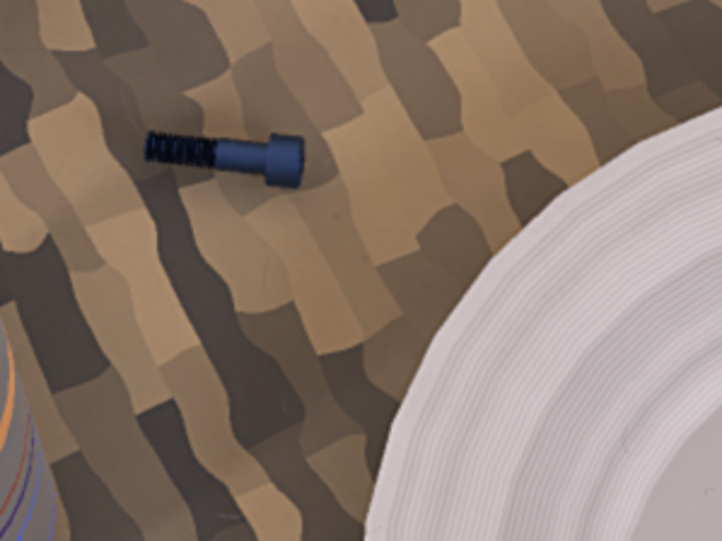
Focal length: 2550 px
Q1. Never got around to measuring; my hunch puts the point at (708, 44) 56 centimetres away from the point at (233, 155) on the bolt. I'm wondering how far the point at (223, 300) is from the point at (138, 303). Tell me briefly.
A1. Close to 1.4 centimetres.

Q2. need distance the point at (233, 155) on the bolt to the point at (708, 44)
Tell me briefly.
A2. Looks like 8.8 centimetres.

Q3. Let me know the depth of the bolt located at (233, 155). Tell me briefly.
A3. Approximately 43.9 centimetres.

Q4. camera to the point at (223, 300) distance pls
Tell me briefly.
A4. The point at (223, 300) sits about 43.6 centimetres away.

